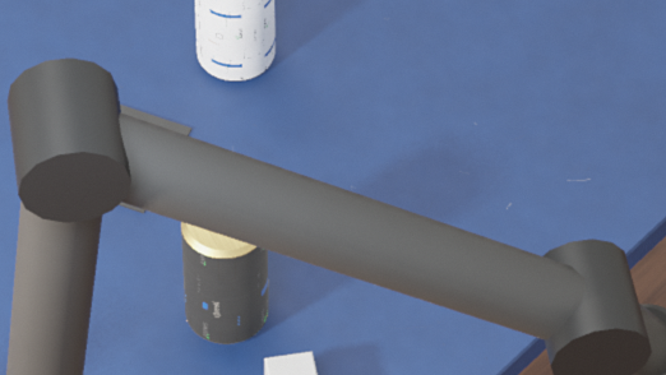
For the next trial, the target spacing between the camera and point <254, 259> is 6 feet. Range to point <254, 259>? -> approx. 7.1 feet
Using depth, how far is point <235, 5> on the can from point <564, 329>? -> approx. 2.5 feet
